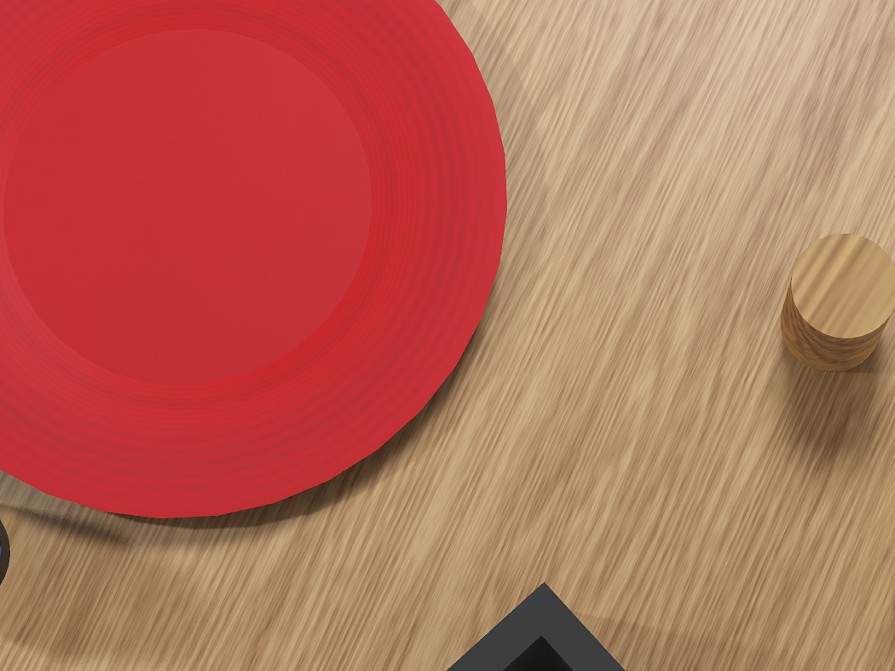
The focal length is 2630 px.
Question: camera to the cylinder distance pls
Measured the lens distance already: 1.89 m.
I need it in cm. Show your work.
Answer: Distance from the camera ≈ 189.0 cm, as given
Answer: 189.0 cm
